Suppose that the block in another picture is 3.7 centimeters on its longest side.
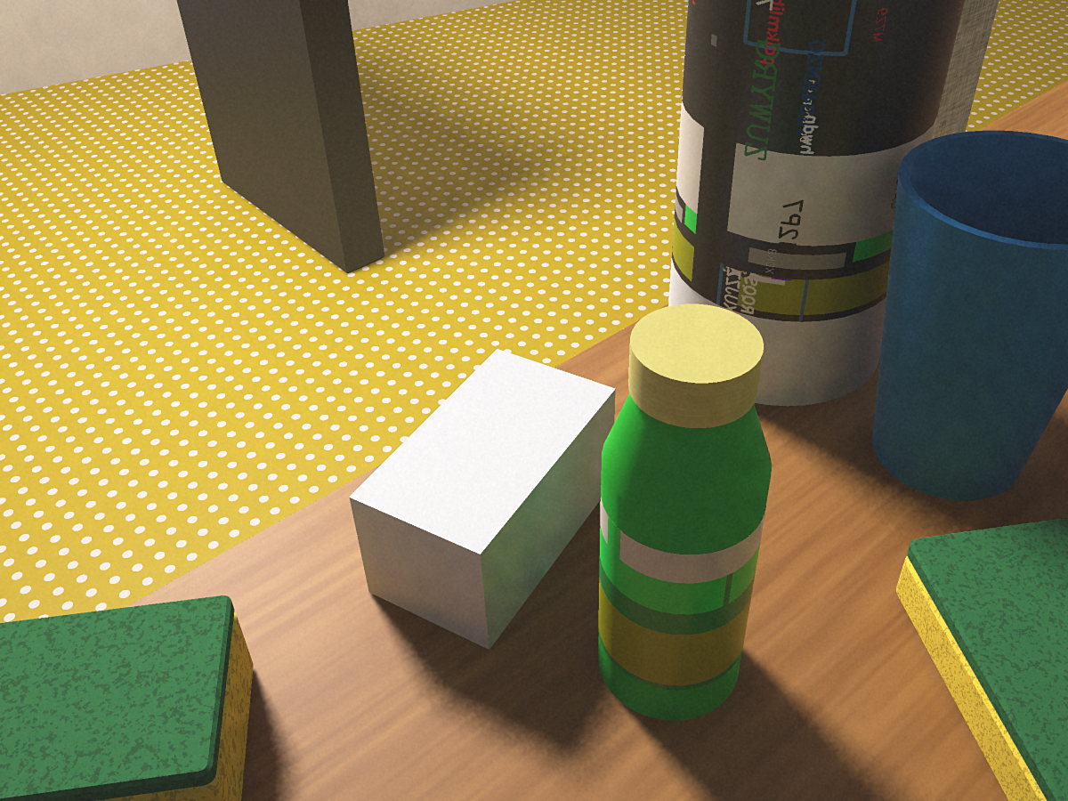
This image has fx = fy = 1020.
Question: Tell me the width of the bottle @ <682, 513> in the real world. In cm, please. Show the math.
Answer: Depth ≈ 25.2 cm
Edge pixels: (601, 510), (765, 514)
Size in the image = √((765 − 601)² + (514 − 510)²) = 164 px
Real size = depth × size in the image ÷ focal length = 25.2 × 164 ÷ 1020 = 4.1 cm
